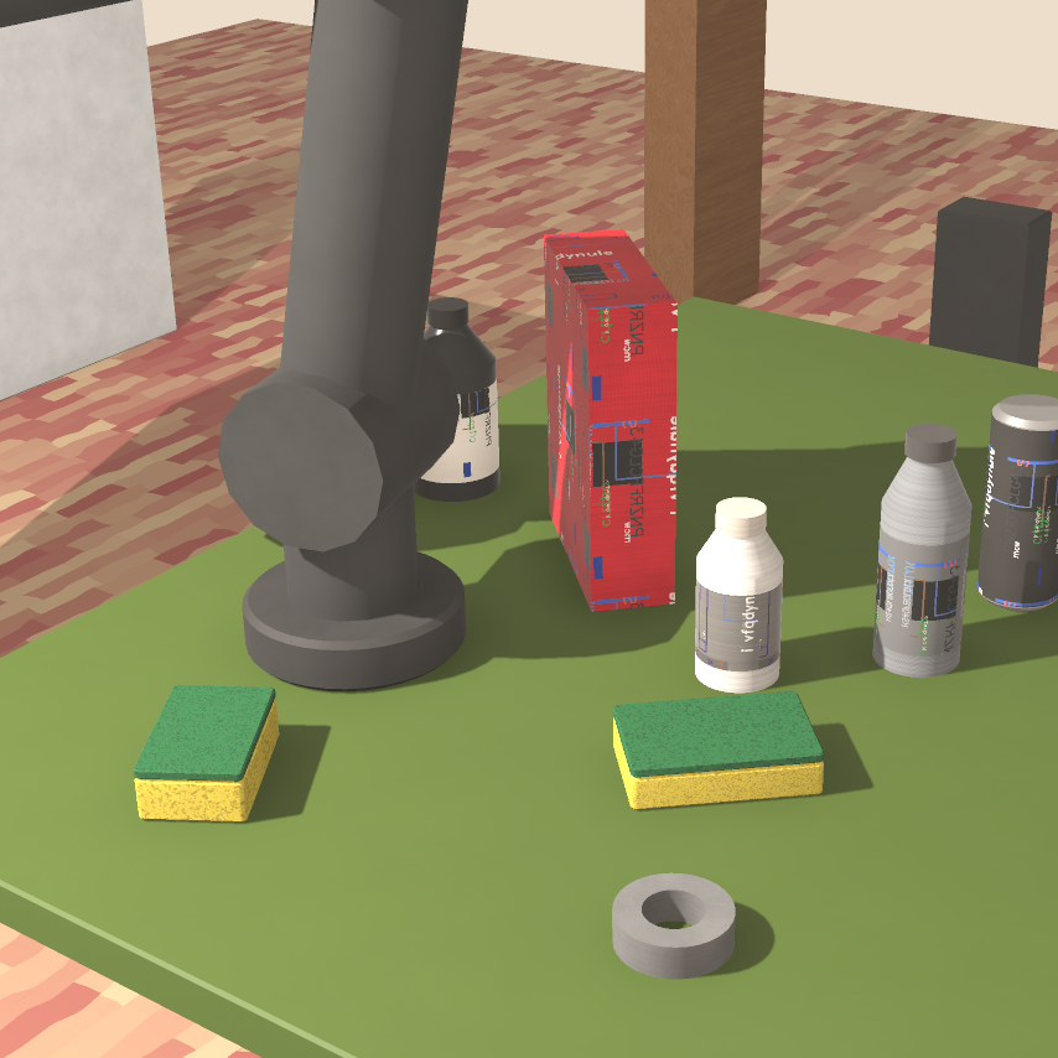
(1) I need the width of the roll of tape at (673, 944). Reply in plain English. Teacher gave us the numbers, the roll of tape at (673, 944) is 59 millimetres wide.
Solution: 59 millimetres
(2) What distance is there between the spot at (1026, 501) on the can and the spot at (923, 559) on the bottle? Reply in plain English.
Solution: It comes to 112 millimetres.
